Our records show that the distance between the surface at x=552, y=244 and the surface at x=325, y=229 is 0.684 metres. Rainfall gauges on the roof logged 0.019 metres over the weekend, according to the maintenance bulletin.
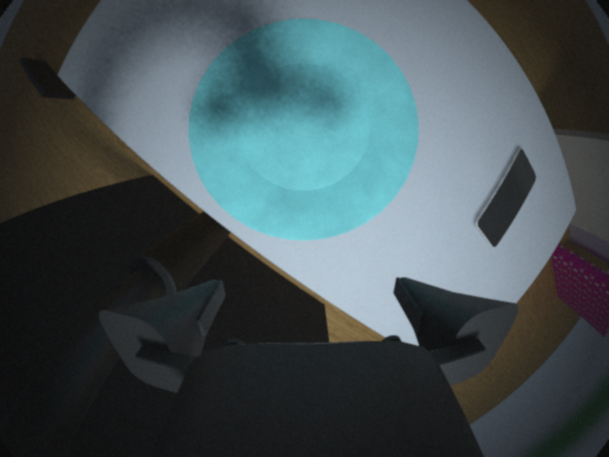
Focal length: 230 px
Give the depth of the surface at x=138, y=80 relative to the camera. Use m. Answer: 0.276
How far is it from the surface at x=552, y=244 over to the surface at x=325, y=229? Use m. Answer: 0.684
